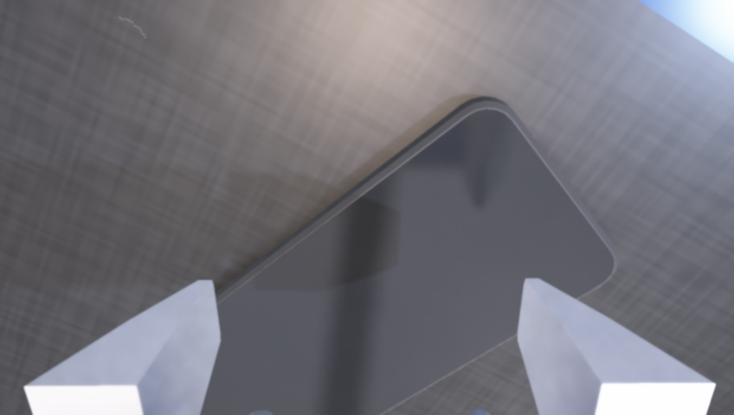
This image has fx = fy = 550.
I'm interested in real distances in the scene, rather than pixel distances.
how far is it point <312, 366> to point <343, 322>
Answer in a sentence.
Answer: Measured in 3D, the distance from point <312, 366> to point <343, 322> is 2.3 cm.
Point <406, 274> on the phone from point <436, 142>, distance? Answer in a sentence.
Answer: The straight-line distance between point <406, 274> on the phone and point <436, 142> is 4.6 cm.
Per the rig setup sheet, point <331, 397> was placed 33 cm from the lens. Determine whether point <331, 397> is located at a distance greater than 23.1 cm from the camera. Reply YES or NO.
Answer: YES
